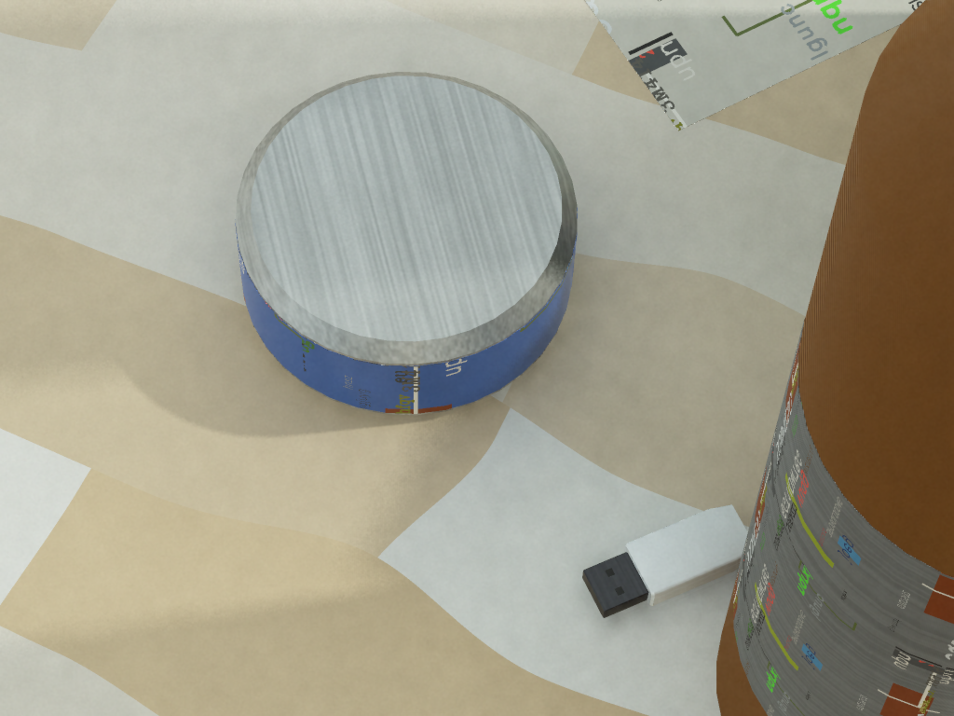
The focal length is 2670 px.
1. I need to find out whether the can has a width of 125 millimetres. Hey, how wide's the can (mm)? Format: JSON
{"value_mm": 83}
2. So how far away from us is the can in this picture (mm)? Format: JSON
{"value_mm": 654}
